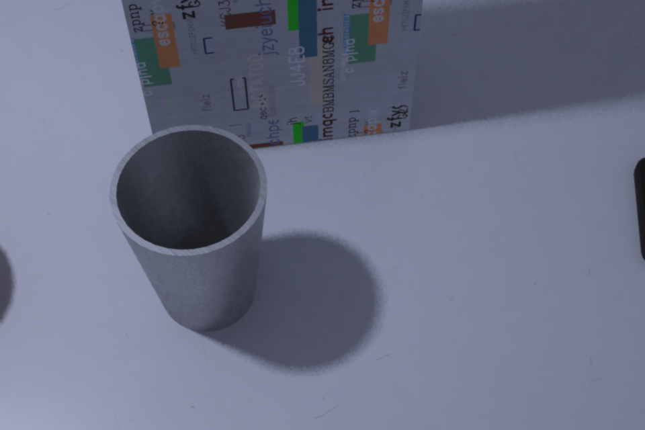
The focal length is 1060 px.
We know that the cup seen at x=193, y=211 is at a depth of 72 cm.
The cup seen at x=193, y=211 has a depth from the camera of 72 cm.
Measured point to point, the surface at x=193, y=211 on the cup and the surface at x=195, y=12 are 13 cm apart.
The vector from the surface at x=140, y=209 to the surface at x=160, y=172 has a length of 3 cm.
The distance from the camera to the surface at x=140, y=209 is 68 cm.
